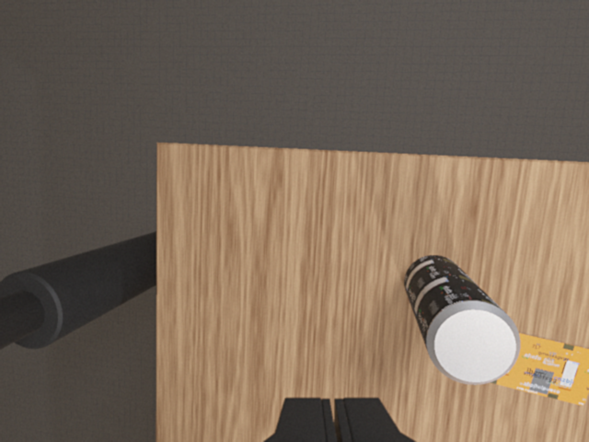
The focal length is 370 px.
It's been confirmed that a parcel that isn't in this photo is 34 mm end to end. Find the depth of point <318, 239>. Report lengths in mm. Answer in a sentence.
It's 366 mm away.

